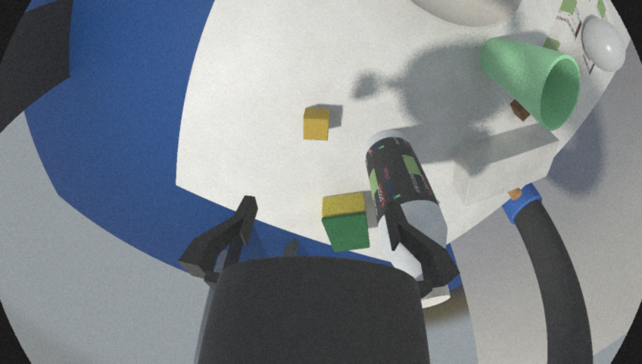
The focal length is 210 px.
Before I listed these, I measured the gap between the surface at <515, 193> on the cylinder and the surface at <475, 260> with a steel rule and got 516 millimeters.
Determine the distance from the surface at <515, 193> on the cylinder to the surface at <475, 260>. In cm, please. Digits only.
51.6
